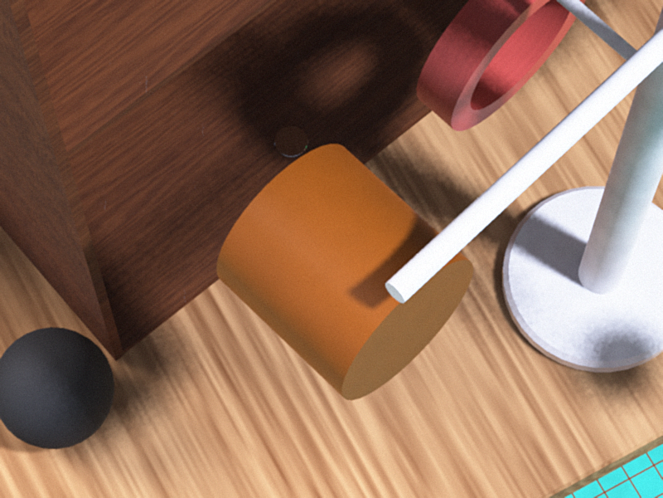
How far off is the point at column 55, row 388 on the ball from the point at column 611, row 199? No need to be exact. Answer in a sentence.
Going straight from the point at column 55, row 388 on the ball to the point at column 611, row 199 covers 12 inches.
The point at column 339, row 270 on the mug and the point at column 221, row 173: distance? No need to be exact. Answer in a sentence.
The segment joining the point at column 339, row 270 on the mug and the point at column 221, row 173 has a length of 14 inches.
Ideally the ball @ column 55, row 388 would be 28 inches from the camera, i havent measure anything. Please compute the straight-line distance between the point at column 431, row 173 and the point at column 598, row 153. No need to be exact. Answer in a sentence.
Going straight from the point at column 431, row 173 to the point at column 598, row 153 covers 4 inches.
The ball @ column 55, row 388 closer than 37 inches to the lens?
no
